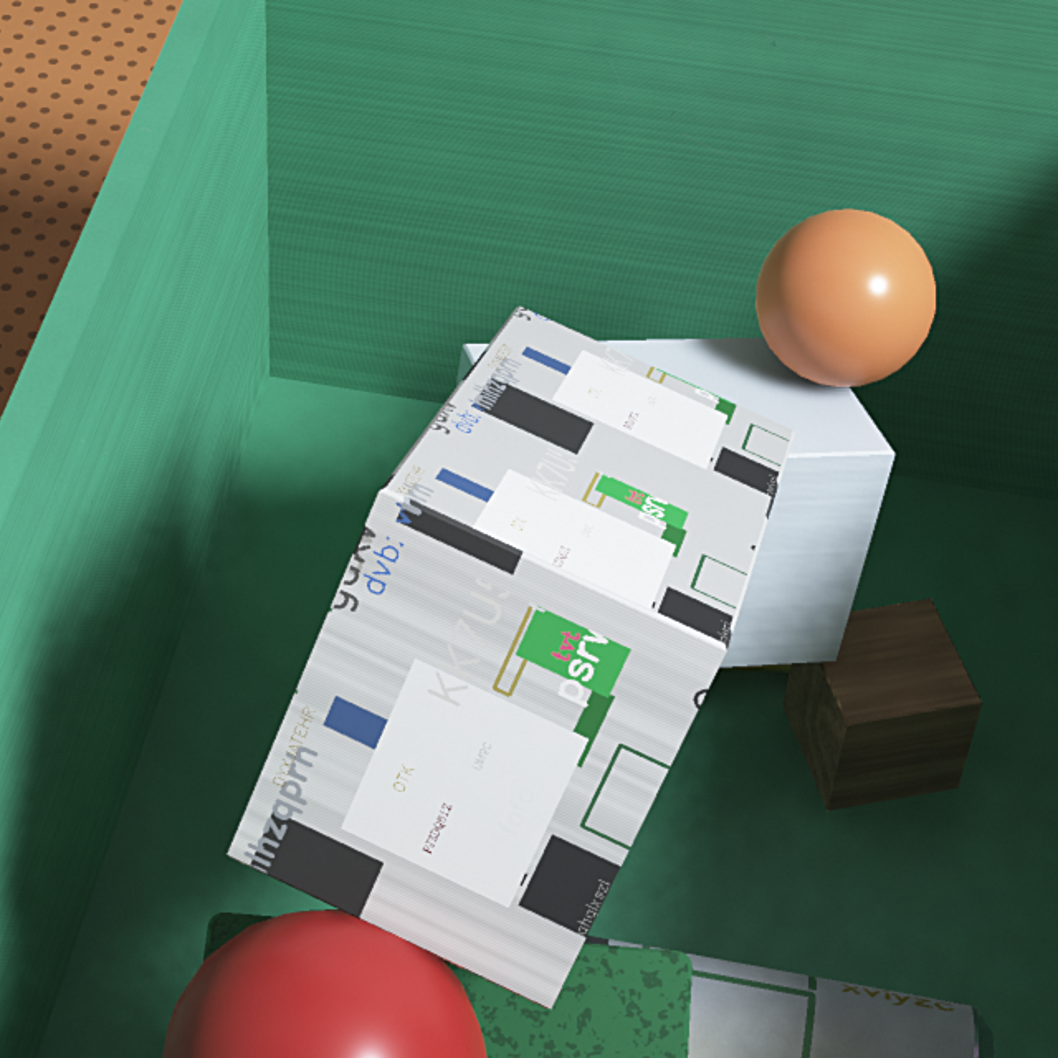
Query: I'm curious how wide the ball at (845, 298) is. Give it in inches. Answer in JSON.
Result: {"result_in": 1.6}
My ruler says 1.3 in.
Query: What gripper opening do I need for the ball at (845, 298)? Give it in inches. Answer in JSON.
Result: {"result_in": 1.3}
